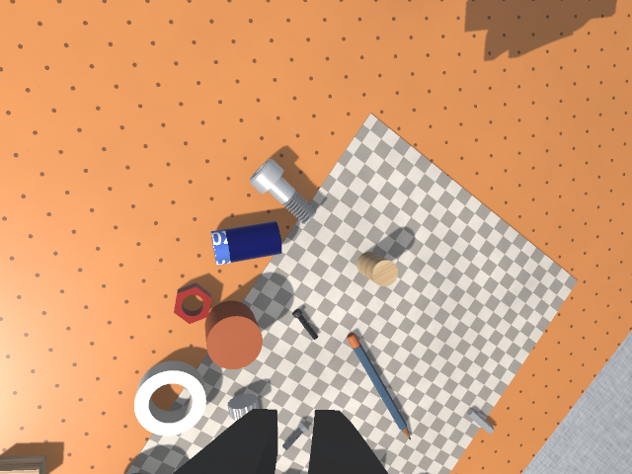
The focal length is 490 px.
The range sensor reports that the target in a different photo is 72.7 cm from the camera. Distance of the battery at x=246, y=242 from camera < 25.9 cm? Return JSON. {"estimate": false}
